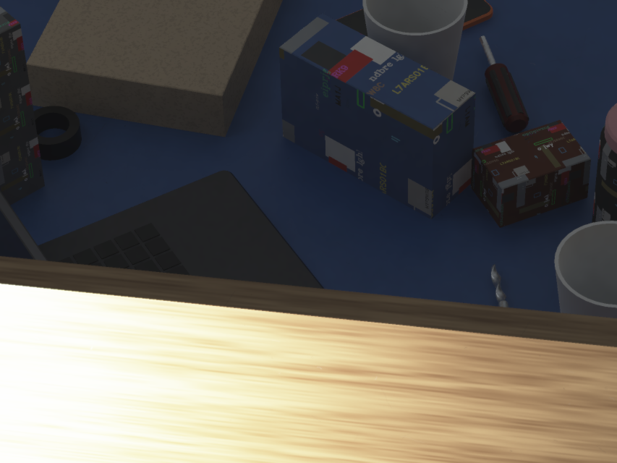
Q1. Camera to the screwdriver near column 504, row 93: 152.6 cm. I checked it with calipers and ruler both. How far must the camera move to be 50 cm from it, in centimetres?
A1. 102.6 cm

